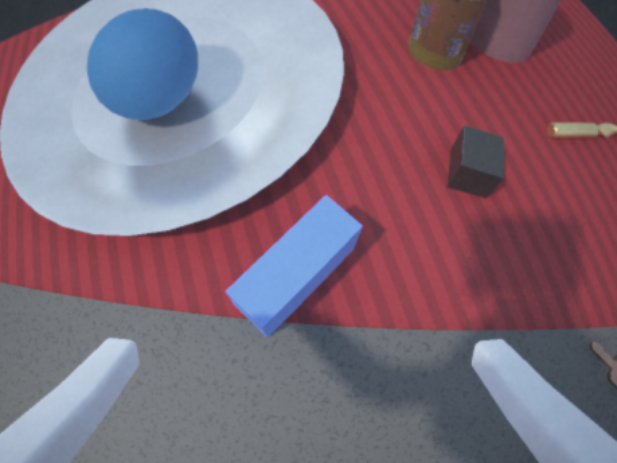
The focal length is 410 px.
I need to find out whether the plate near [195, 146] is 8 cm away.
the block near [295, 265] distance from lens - 18 cm
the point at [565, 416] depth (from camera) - 7 cm
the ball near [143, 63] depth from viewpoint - 19 cm
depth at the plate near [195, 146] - 24 cm
